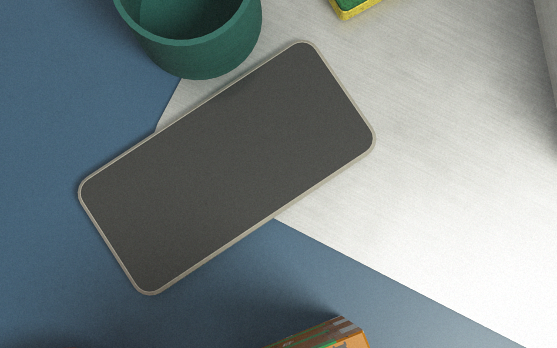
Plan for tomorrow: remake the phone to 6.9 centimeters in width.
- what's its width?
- About 7.4 centimeters.
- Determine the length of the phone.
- About 15.3 centimeters.
